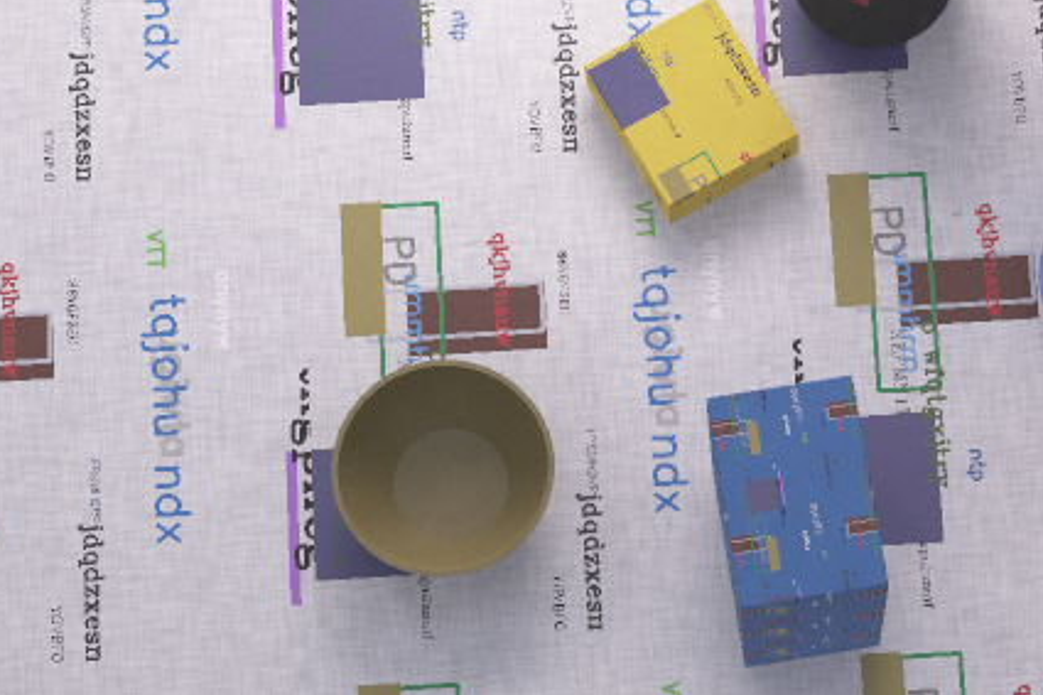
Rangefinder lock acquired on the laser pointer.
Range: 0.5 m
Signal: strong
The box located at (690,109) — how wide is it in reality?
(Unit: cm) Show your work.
Depth ≈ 166.9 cm
Edge pixels: (627, 147), (758, 68)
Size in the image = √((758 − 627)² + (147 − 68)²) = 153 px
Focal length ≈ 3340 px
True size = depth × size in the image / focal length = 166.9 × 153 / 3340 = 7.6 cm
